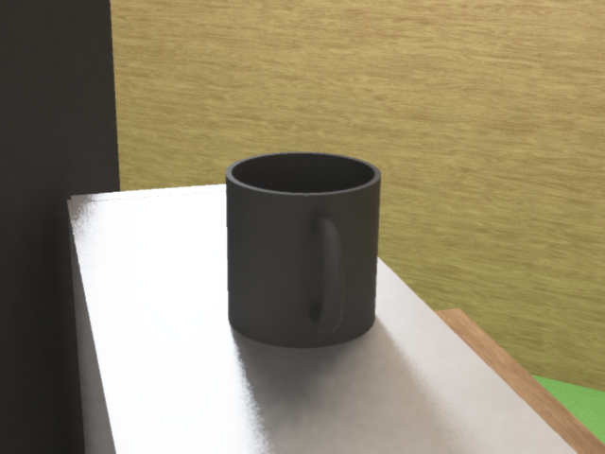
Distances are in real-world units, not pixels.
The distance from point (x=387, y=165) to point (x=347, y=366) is 267 cm.
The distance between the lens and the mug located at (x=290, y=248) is 47 cm.
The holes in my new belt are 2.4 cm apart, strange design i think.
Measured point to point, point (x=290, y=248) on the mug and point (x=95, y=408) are 16 cm apart.
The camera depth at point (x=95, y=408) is 53 cm.
